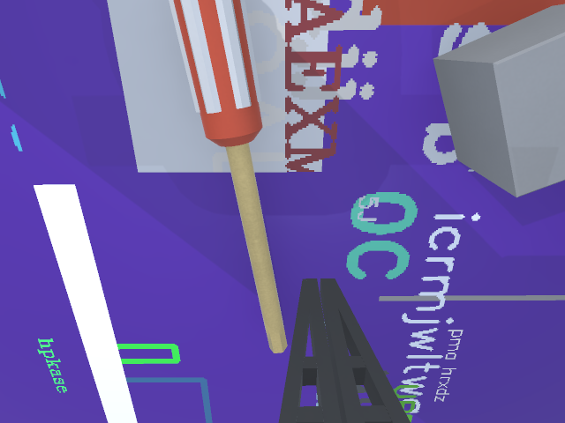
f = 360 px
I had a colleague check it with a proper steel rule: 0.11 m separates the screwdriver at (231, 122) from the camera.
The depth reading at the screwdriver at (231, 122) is 0.11 m.
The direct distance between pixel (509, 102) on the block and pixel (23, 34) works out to 0.15 m.
